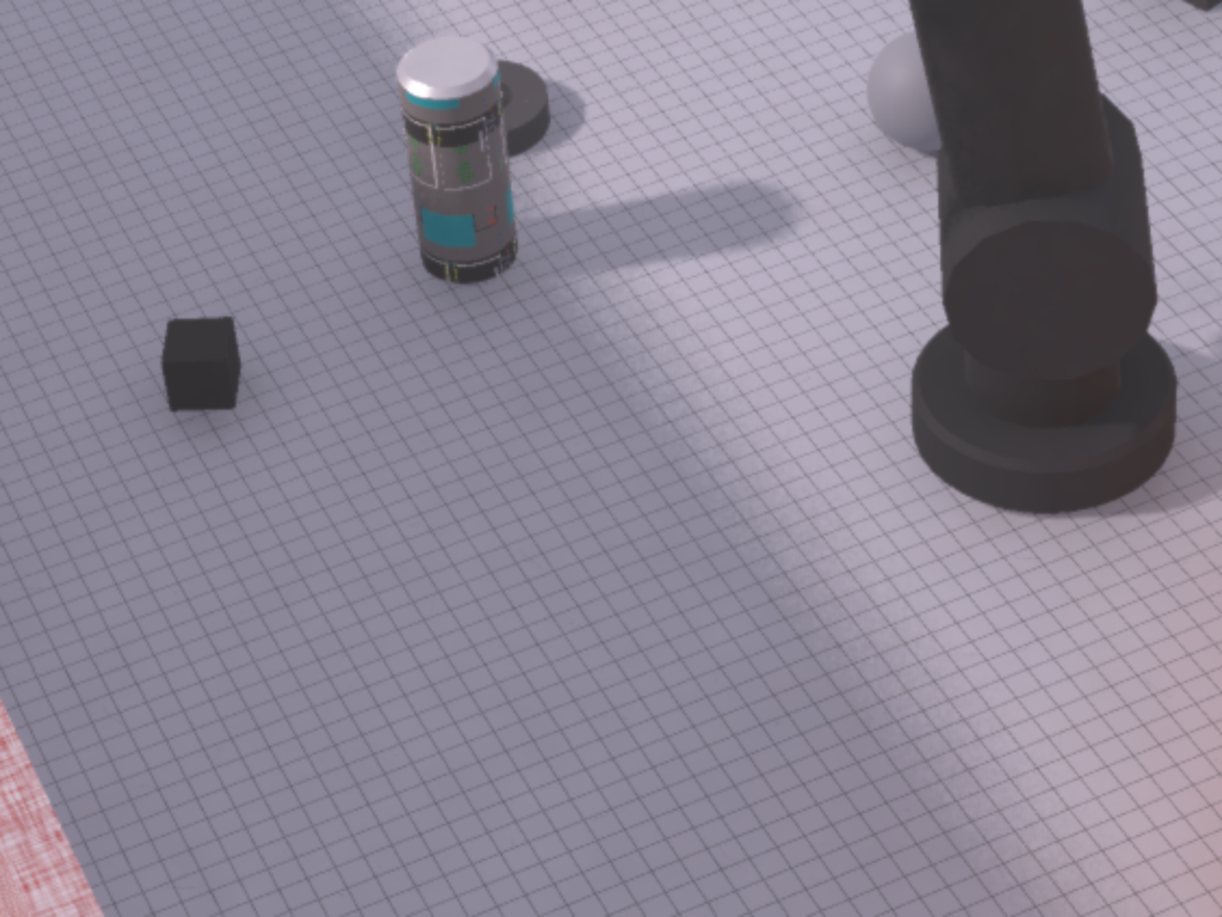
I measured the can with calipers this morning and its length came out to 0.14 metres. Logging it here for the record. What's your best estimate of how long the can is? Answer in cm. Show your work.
Physical size ~ 14.0 cm (from the question)
Answer: 14.0 cm
